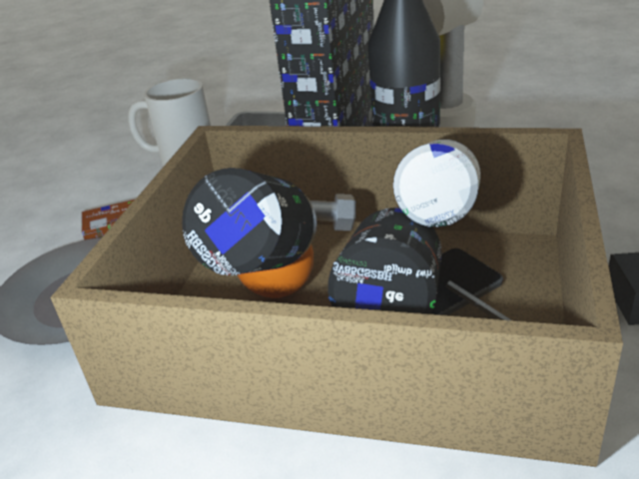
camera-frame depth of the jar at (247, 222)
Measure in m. The jar at (247, 222) sits 0.497 metres from the camera.
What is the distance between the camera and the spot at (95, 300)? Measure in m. The camera sees the spot at (95, 300) at a depth of 0.492 metres.
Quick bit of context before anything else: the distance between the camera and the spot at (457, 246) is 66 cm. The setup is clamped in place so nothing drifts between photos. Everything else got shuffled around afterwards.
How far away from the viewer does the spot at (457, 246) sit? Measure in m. The range from the camera to the spot at (457, 246) is 0.66 metres.
